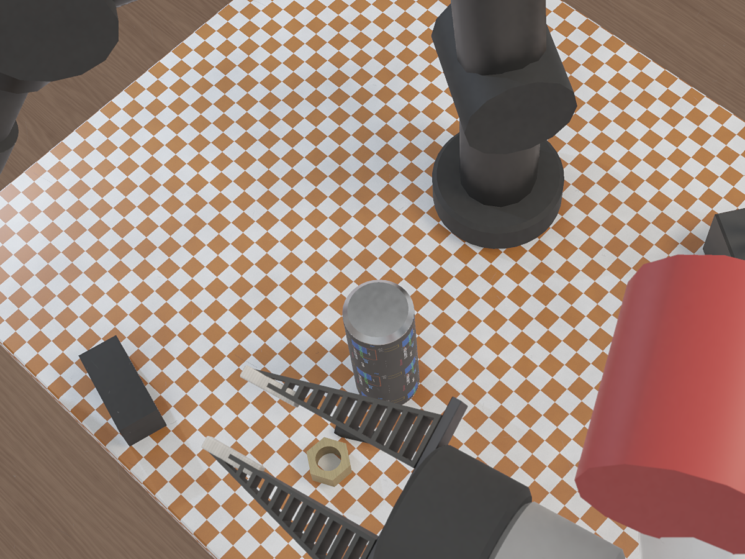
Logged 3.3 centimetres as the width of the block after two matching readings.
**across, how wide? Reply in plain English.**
The width of the block is 3.3 centimetres.

